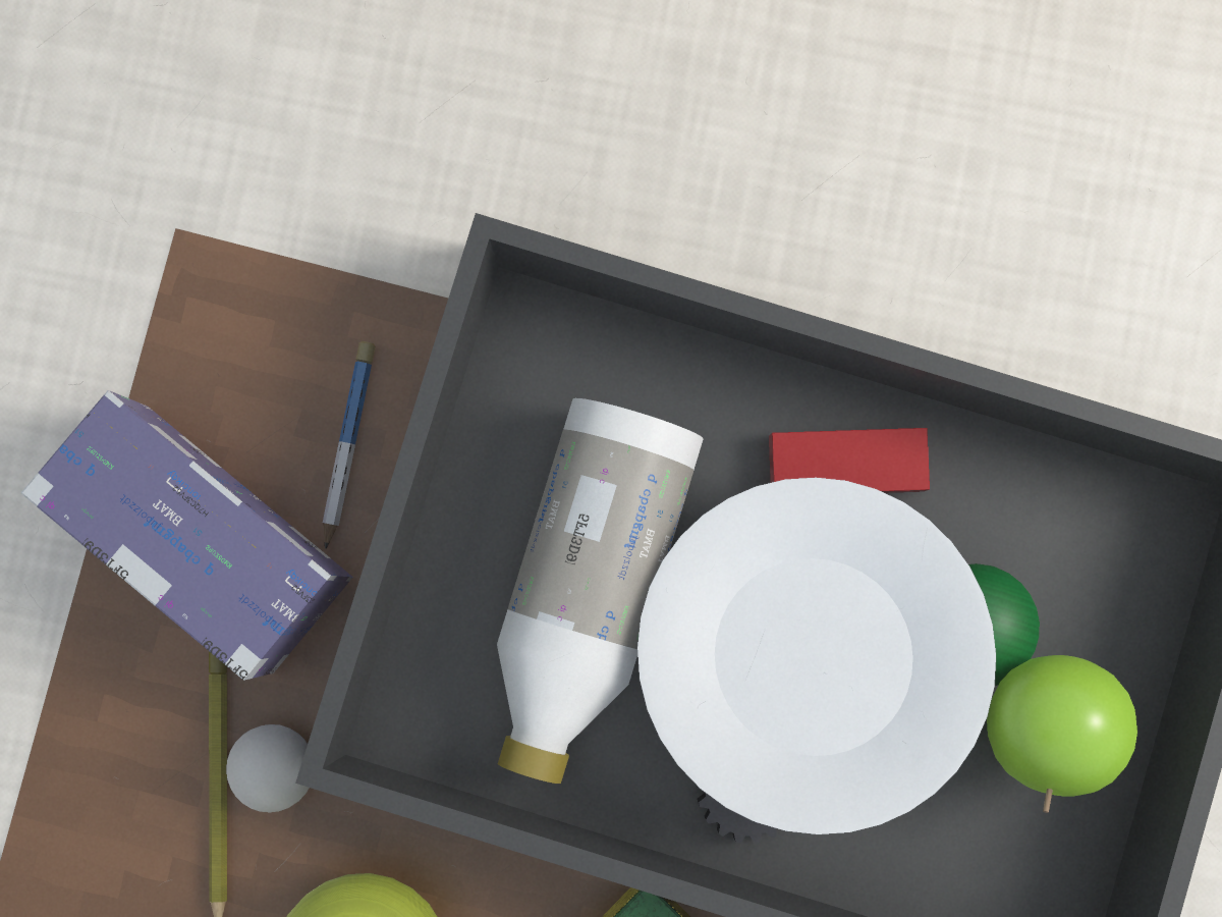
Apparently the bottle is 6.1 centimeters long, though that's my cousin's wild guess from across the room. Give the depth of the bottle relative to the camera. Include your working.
Actual span ≈ 16.8 cm
Edges: (528, 775), (639, 413)
Span in the image = √((639 - 528)² + (775 - 413)²) = 379 px
Focal length ≈ 1890 px
Depth = focal length × actual span / span in the image = 1890 × 16.8 / 379 = 83.8 cm
